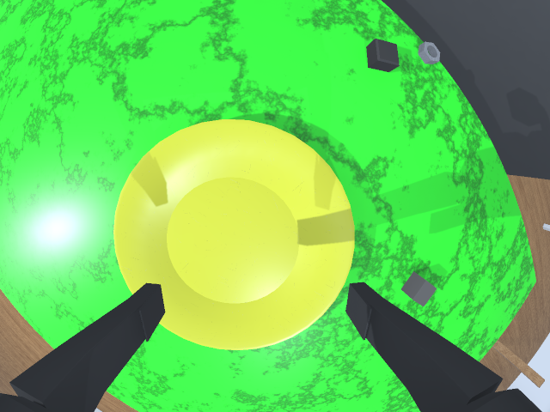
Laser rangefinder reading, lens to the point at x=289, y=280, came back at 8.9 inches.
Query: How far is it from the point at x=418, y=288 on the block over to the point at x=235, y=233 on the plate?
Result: 7.9 inches
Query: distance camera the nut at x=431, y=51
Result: 8 inches from the camera.
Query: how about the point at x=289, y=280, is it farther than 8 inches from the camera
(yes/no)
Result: Yes
